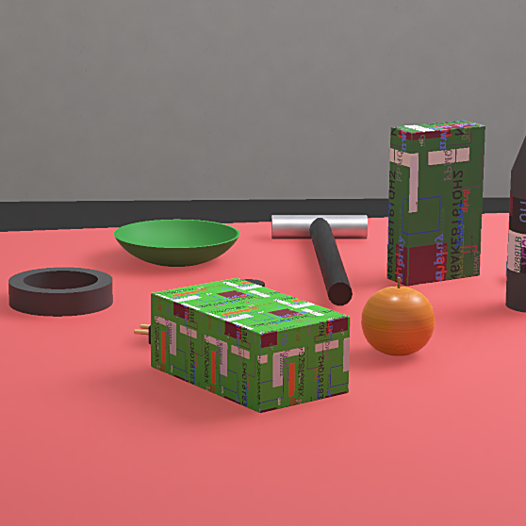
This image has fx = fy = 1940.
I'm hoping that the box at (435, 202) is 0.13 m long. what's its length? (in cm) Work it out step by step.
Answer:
Depth: about 204.3 cm
Edges: (433, 282), (438, 122)
Apparent span = sqrt((438 - 433)^2 + (282 - 122)^2) = 160 px
Actual span = depth * apparent span / focal length = 204.3 * 160 / 1940 = 16.8 cm
